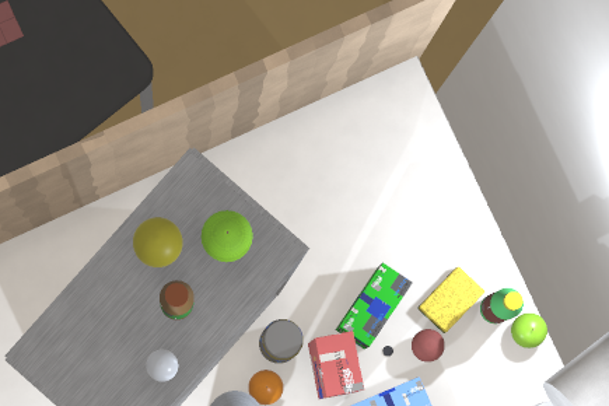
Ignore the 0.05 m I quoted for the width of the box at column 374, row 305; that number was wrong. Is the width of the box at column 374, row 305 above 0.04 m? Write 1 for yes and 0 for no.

1

